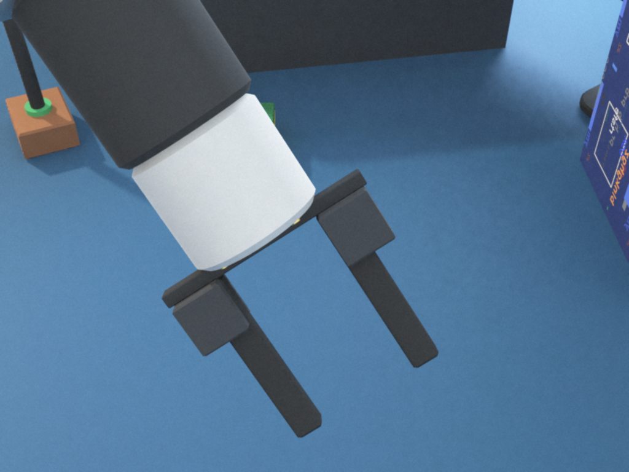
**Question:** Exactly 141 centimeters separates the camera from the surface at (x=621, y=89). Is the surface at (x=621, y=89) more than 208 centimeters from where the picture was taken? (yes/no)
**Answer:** No

